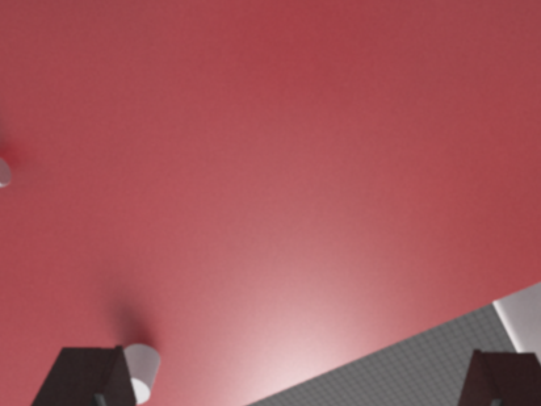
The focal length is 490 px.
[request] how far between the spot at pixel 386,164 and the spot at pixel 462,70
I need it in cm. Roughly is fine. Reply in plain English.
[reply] ~6 centimetres
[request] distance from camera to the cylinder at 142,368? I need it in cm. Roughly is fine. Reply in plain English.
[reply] About 32 centimetres.
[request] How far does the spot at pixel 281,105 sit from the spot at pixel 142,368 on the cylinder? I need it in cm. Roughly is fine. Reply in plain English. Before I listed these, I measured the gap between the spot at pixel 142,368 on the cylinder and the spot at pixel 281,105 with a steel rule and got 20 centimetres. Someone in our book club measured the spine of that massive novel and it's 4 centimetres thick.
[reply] 20 centimetres, going by the figure you gave.
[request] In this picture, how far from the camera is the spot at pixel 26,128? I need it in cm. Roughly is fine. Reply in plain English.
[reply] The depth is 27 centimetres.
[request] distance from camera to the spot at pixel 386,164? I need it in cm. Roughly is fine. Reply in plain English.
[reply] The camera is 27 centimetres from the spot at pixel 386,164.
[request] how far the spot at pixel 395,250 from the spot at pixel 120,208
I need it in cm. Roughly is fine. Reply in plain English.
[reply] 17 centimetres
